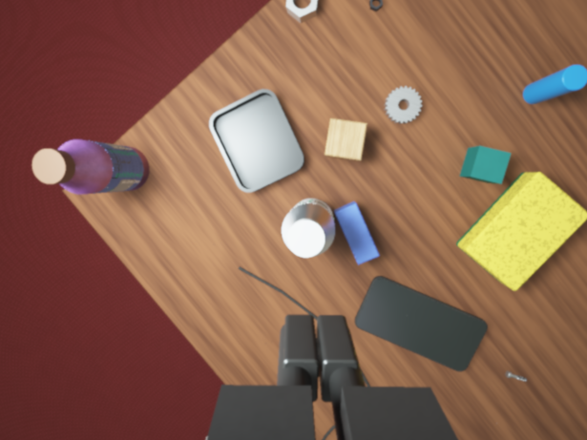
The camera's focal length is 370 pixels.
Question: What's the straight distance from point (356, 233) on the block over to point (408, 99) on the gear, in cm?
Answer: 15.5 cm

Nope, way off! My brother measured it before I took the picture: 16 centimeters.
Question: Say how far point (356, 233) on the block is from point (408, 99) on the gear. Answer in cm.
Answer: 16 cm

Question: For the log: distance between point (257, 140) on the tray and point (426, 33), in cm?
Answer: 22.4 cm

